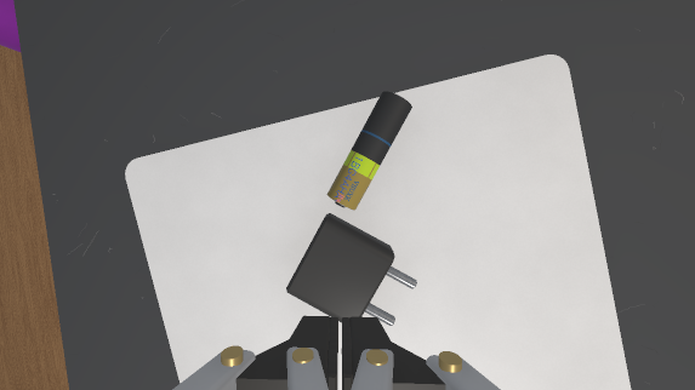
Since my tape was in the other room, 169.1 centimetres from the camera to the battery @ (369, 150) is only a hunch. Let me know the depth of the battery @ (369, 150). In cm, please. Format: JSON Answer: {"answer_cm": 12}
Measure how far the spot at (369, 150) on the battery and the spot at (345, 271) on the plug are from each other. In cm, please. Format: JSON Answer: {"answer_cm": 5}
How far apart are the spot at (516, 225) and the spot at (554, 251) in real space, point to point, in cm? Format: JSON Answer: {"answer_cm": 2}
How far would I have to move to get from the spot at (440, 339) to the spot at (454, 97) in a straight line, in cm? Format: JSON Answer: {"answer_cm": 11.1}
